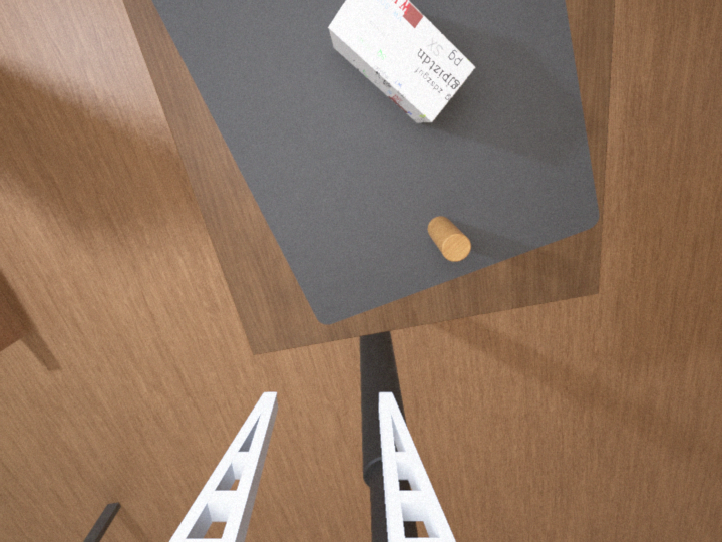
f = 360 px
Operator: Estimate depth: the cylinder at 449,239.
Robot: 39.2 cm
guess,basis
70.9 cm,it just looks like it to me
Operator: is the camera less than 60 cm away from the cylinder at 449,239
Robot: Yep
